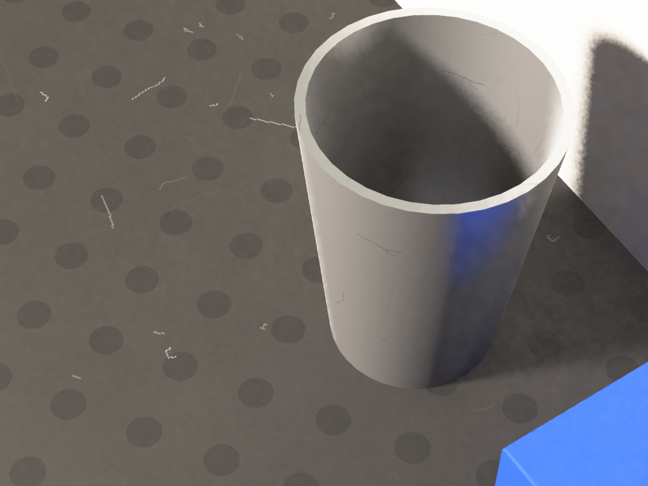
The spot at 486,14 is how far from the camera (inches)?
20.7 inches
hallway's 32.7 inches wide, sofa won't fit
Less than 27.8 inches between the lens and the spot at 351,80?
yes
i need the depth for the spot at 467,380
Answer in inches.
18.9 inches
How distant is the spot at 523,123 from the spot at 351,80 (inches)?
2 inches
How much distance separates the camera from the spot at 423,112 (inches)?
18.2 inches
